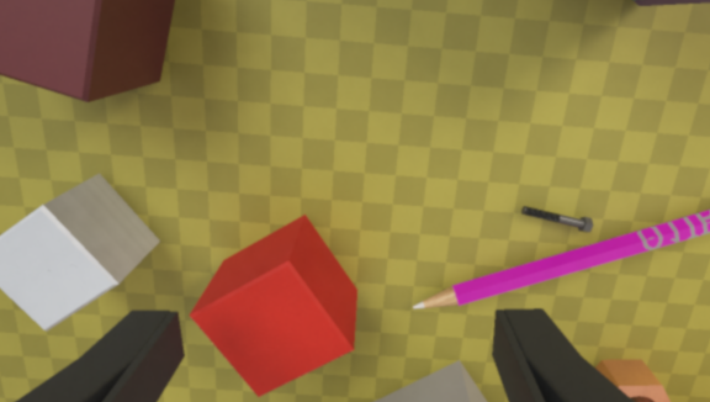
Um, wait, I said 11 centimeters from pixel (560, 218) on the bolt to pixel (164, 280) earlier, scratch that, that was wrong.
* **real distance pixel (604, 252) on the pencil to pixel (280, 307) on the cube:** 10 centimeters
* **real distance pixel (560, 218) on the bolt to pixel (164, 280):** 14 centimeters
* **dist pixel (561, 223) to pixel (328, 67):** 9 centimeters
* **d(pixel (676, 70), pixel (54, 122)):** 19 centimeters
